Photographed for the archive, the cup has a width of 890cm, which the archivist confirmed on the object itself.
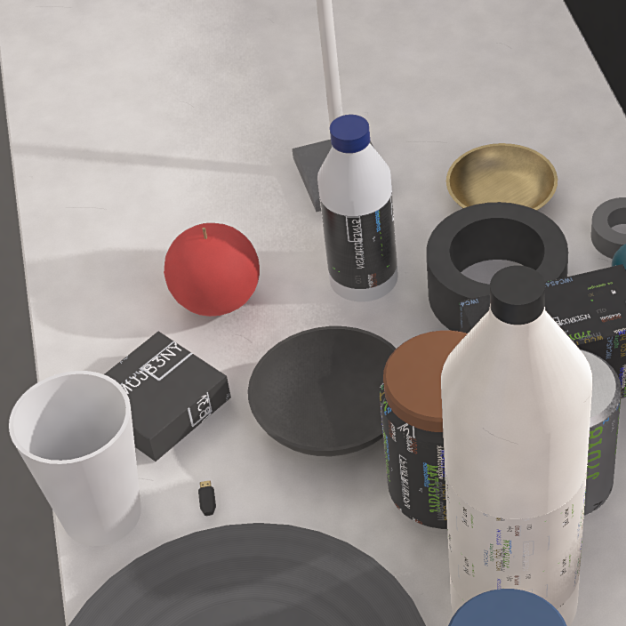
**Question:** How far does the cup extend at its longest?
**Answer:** approximately 12.6cm

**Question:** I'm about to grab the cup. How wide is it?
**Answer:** It looks closer to 7.5cm, so I'd double-check that 890cm.

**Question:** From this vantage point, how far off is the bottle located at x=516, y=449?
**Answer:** approximately 87.7cm

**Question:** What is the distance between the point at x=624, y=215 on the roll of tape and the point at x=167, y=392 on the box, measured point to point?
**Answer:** approximately 41.5cm

